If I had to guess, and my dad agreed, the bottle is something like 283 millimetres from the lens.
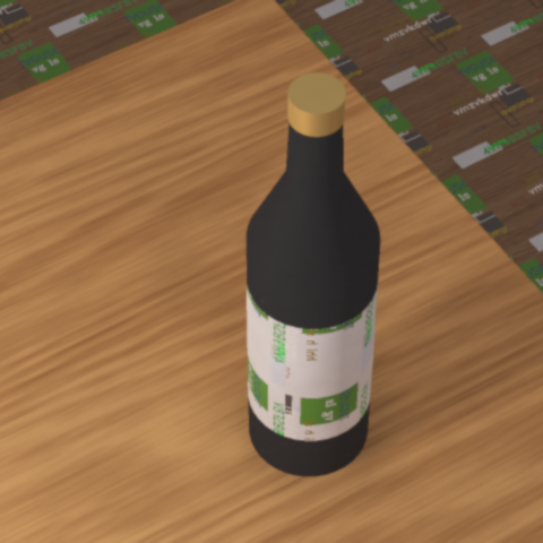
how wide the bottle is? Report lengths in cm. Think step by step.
Depth ≈ 111.8 cm
Opposite edges: (247, 275), (378, 274)
Size in the image = √((378 - 247)² + (275 - 274)²) = 131 px
Focal length ≈ 1980 px
Physical size = depth · size in the image / focal length = 111.8 · 131 / 1980 = 7.4 cm
